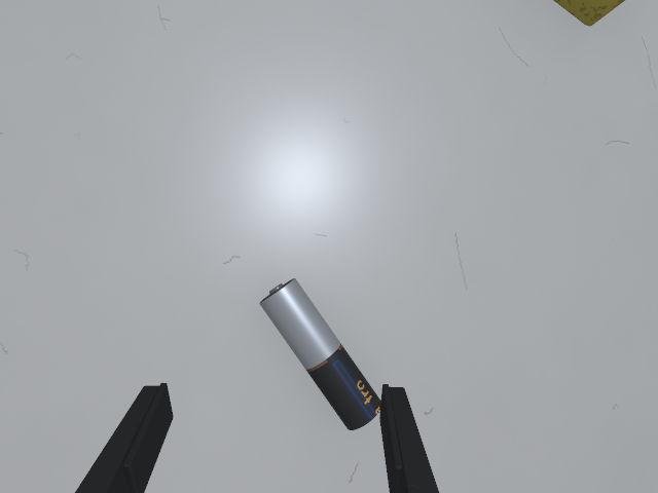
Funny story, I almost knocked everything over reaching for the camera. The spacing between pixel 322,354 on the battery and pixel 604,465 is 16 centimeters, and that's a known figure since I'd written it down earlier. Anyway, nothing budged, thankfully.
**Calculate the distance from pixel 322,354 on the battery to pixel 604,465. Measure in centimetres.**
16 centimetres

